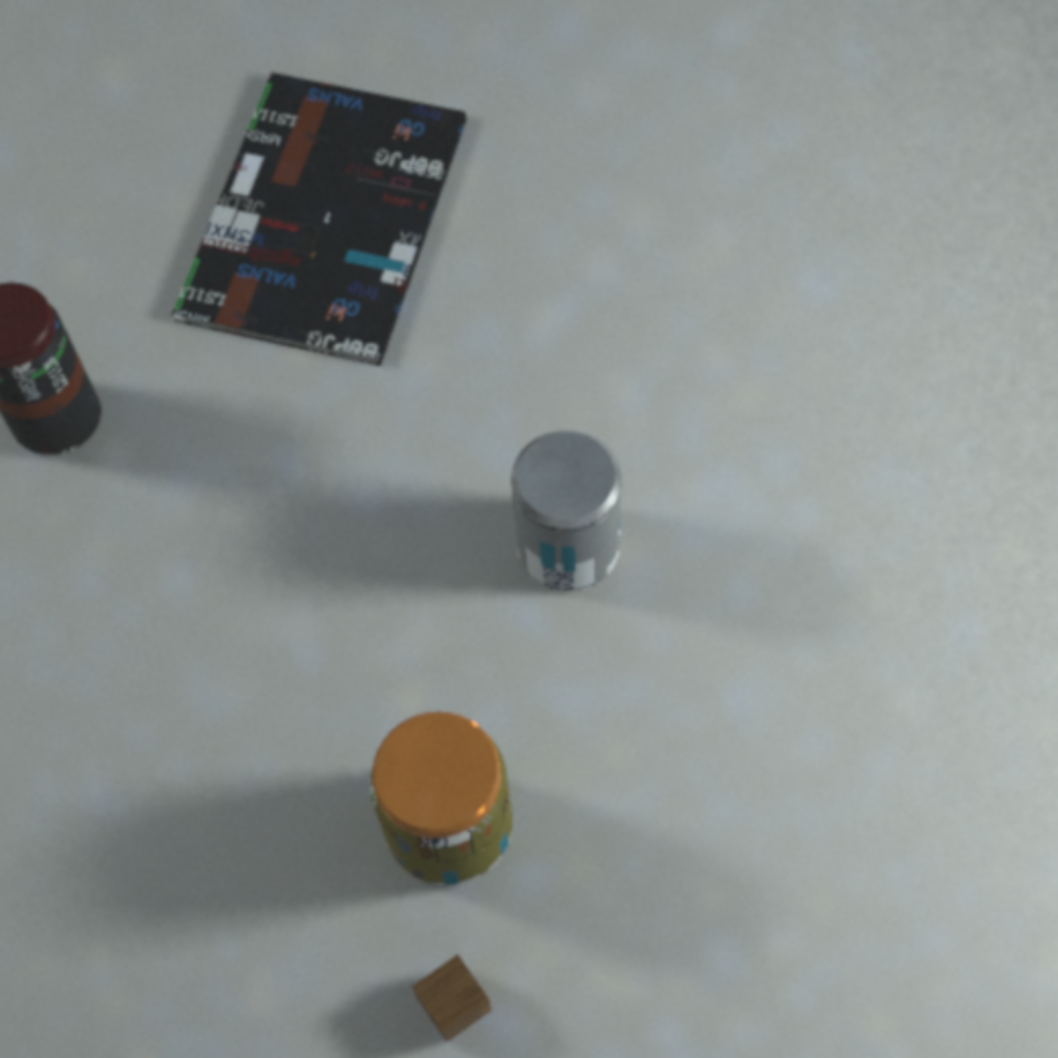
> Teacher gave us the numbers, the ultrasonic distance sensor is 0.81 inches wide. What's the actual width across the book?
7 inches.
